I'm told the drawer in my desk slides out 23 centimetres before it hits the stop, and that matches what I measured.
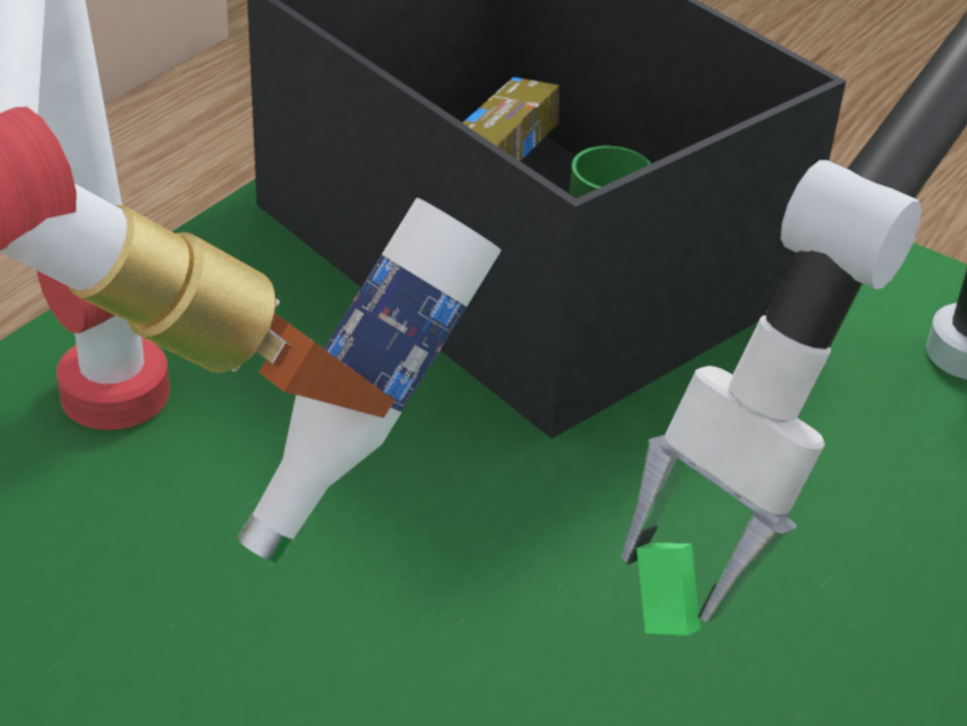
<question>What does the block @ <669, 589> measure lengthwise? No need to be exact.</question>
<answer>Around 6 centimetres long.</answer>
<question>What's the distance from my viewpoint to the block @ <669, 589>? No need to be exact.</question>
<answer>100 centimetres, roughly.</answer>
